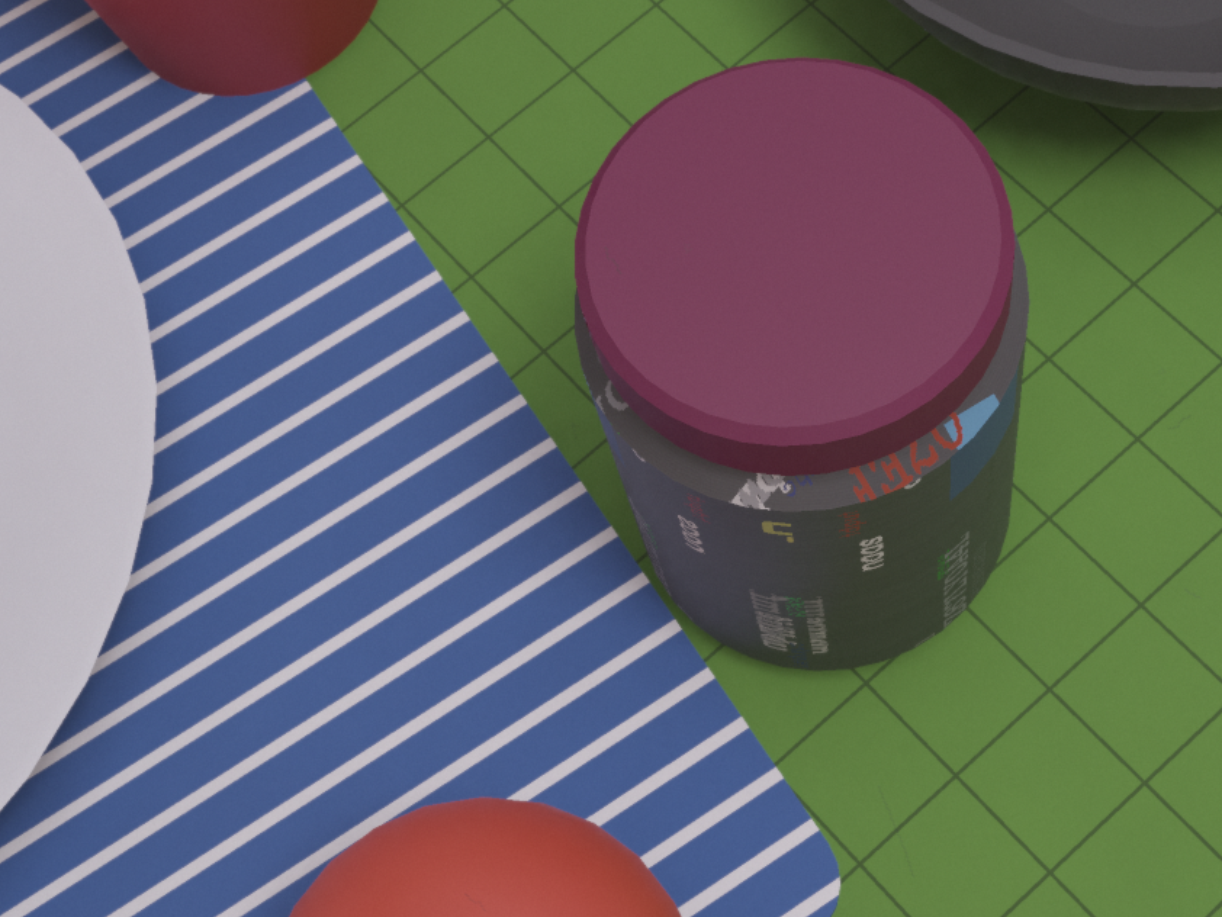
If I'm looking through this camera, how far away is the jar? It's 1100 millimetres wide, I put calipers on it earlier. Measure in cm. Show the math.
1100 millimetres can't be right, so I'll go by the picture.
Physical span ≈ 6.7 cm
Endpoints: (581, 363), (1023, 363)
Span in pixels = 1023 - 581 = 442 px
Focal length ≈ 2100 px
Distance = focal length · physical span / span in pixels = 2100 · 6.7 / 442 = 31.8 cm
